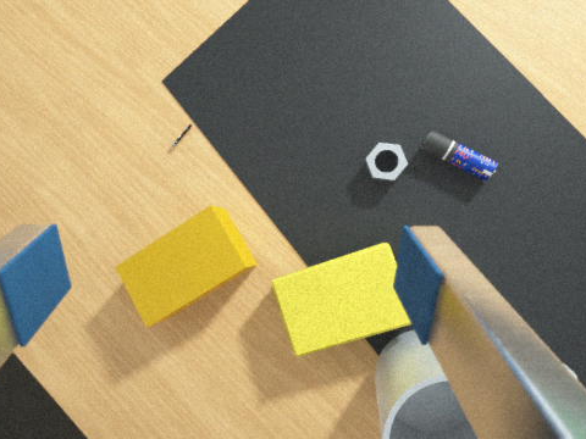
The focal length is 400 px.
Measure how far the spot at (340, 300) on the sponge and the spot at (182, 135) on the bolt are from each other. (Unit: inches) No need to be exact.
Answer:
about 7 in
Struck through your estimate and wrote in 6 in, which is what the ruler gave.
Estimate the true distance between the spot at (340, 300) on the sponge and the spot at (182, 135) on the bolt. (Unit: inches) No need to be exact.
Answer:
6 in
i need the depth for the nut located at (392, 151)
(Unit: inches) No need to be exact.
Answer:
about 9 in
